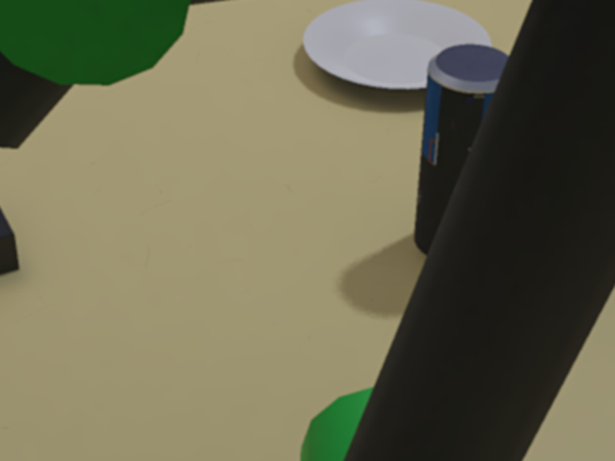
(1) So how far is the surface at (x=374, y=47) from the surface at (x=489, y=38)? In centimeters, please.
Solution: They're about 9 centimeters apart.
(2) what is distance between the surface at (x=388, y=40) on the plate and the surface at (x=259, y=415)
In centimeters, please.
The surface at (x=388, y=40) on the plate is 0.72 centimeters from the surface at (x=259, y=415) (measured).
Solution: Roughly 43.3 centimeters. The 0.72 centimeters figure must have the wrong number or unit.
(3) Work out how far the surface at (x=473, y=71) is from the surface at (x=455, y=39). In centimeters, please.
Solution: Approximately 29.6 centimeters.
